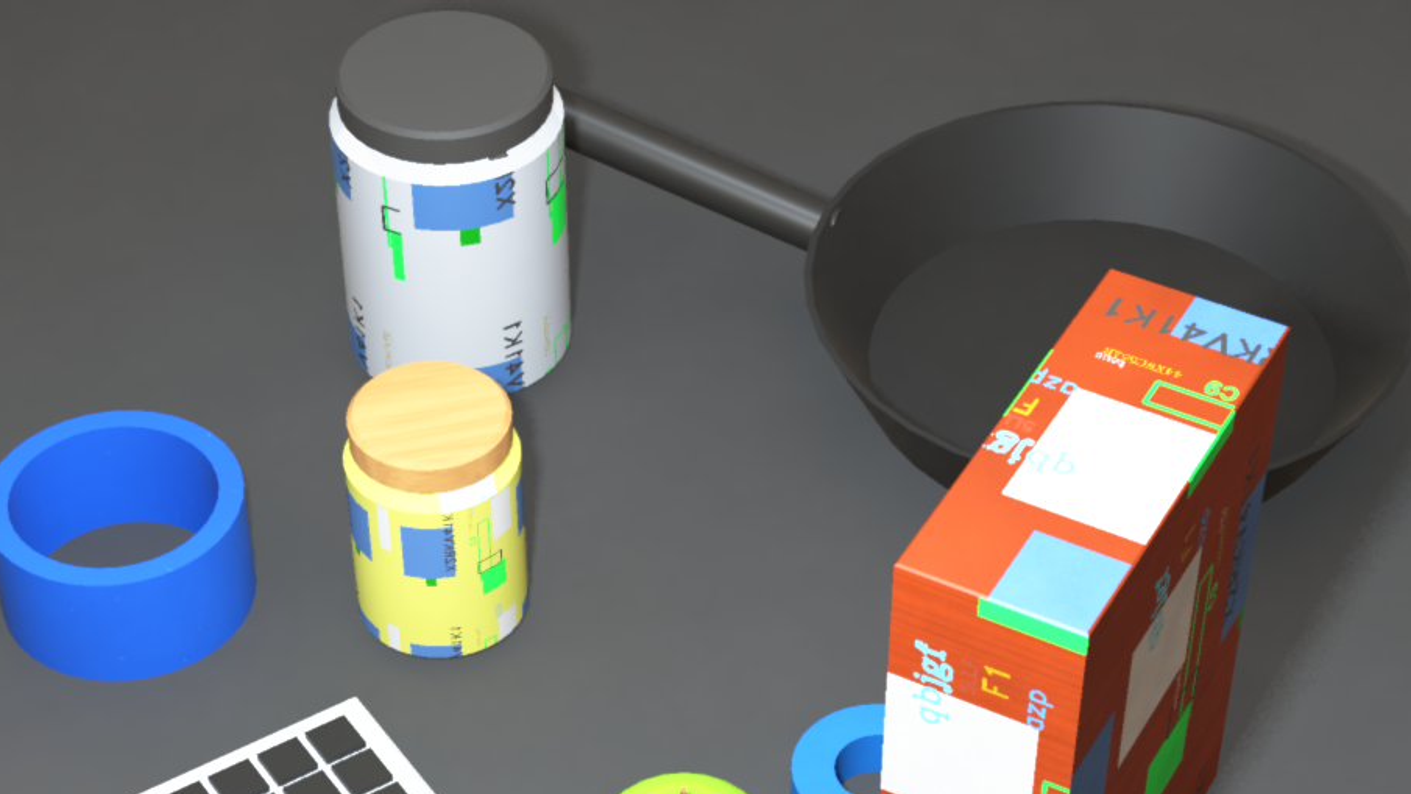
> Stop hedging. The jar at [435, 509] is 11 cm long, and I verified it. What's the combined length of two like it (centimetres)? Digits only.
22
